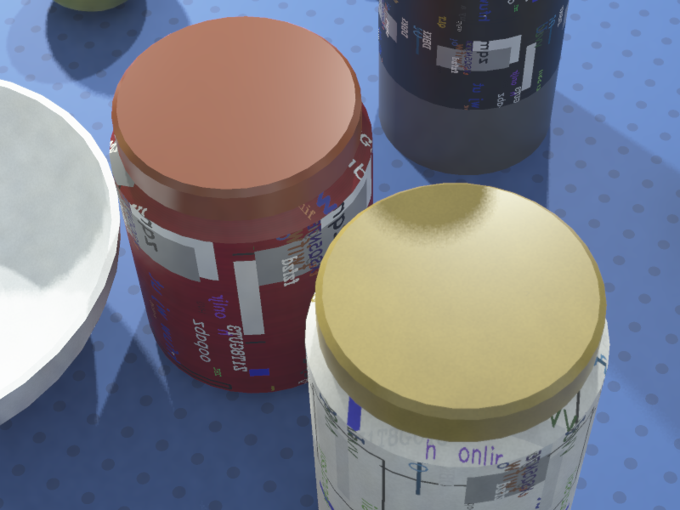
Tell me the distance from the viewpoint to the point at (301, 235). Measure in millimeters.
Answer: 417
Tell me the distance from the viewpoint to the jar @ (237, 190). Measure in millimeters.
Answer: 399
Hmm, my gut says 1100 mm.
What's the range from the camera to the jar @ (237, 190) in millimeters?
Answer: 399
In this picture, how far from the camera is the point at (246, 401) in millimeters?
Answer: 488
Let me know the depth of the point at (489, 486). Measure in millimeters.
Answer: 339
